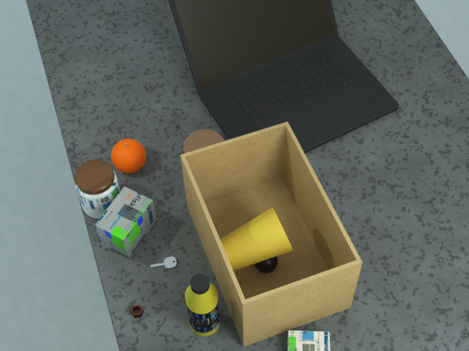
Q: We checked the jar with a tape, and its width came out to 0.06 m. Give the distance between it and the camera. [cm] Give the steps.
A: True size = 6.0 cm, as given
Edges: (78, 195), (117, 181)
Size in pixels = √((117 − 78)² + (195 − 181)²) = 41 px
Focal length ≈ 760 px
Distance = focal length × true size / size in pixels = 760 × 6.0 / 41 = 111.2 cm
